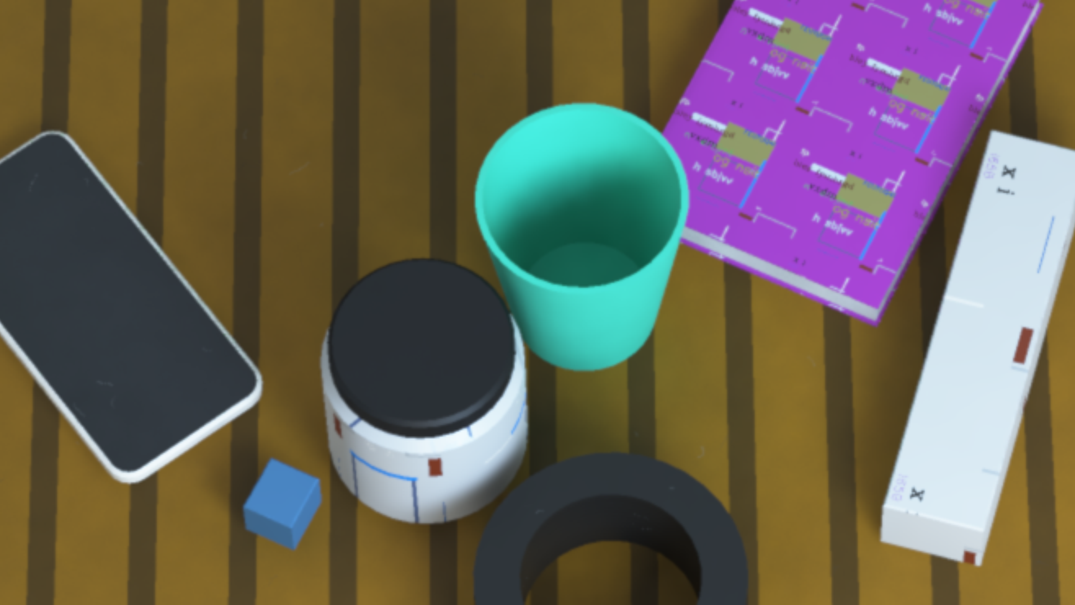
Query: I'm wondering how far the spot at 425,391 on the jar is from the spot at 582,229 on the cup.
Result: 0.16 metres
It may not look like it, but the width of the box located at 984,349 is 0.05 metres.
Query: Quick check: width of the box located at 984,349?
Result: 0.05 metres
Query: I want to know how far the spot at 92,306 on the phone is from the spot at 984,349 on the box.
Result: 0.42 metres
